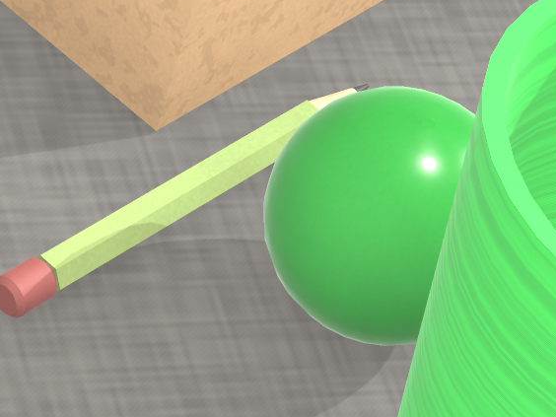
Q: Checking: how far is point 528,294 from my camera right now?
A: About 0.362 m.
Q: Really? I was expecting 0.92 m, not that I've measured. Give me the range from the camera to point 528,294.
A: Point 528,294 sits about 0.362 m away.
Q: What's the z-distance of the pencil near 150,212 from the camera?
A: I'd estimate 0.495 m.
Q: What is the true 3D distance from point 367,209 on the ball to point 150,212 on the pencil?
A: About 0.045 m apart.
